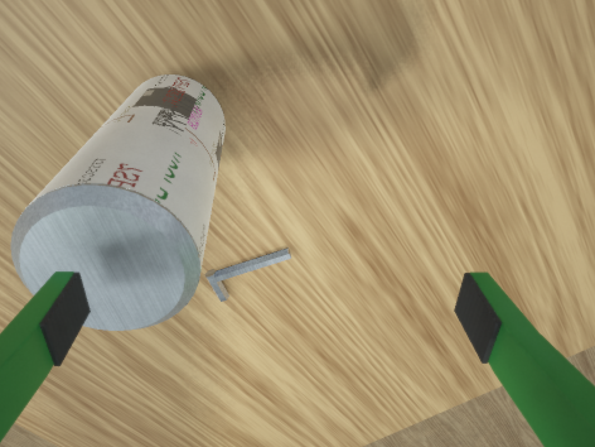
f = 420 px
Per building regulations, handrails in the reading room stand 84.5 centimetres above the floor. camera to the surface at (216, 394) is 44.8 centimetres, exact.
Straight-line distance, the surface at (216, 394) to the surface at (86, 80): 33 centimetres.
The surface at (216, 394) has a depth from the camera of 44.8 centimetres.
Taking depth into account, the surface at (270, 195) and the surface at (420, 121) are 12.3 centimetres apart.
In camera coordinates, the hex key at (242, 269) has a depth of 35.2 centimetres.
